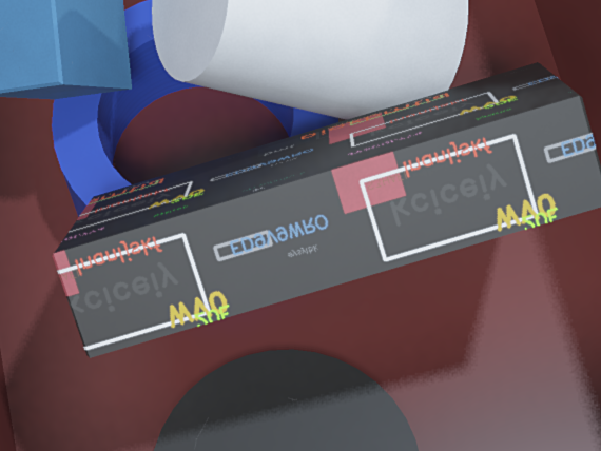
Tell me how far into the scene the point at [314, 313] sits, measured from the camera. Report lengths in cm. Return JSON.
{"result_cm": 62.1}
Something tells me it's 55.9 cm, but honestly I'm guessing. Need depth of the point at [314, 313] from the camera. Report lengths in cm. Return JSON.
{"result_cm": 62.1}
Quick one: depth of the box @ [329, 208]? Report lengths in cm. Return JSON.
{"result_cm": 47.8}
